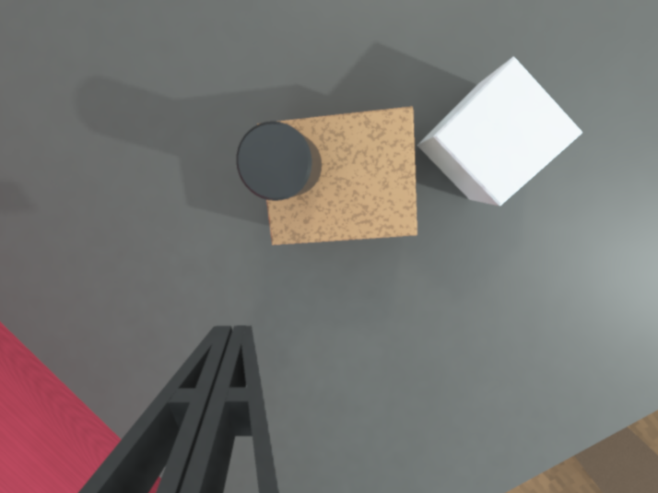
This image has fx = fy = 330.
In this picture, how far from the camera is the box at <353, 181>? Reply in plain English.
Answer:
14cm or so.
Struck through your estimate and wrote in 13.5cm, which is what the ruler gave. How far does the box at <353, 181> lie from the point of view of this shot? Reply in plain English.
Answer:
It's 13.5cm.
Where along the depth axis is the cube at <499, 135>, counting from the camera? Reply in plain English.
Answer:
The camera is 12.6cm from the cube at <499, 135>.
